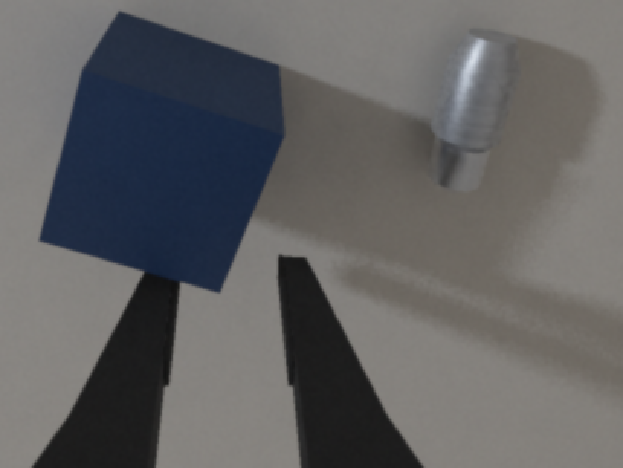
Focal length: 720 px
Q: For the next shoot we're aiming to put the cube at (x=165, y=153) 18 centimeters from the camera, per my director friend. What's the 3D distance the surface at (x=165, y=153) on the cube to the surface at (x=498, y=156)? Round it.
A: 9 centimeters
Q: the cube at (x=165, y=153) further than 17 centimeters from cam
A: No
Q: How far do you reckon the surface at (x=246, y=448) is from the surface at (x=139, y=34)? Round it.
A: 14 centimeters
